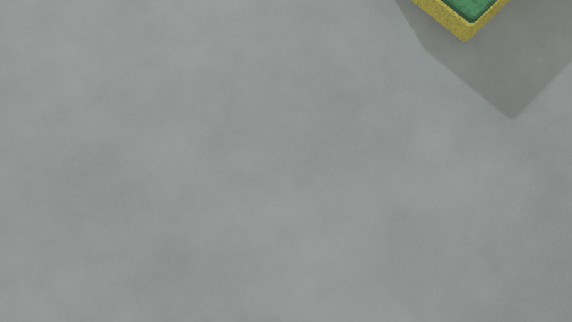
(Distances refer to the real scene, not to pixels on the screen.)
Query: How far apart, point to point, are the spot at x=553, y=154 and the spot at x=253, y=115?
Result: I get 146 millimeters.
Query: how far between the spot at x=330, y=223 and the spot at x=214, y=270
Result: They're about 58 millimeters apart.
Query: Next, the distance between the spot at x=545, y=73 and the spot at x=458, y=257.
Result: 108 millimeters or so.
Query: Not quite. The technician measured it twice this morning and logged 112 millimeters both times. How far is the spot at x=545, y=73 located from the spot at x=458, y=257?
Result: 112 millimeters, going by the figure you gave.
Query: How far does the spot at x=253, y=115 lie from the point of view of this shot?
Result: 548 millimeters from the camera.
